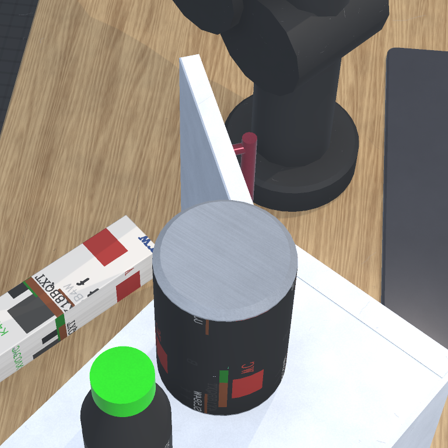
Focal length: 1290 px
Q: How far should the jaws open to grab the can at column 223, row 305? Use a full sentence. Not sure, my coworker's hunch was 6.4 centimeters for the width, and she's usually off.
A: In reality, the can at column 223, row 305 is 7.1 centimeters wide.
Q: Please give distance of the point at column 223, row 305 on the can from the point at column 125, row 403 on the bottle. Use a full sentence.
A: A straight line from the point at column 223, row 305 on the can to the point at column 125, row 403 on the bottle would be 7.9 centimeters long.
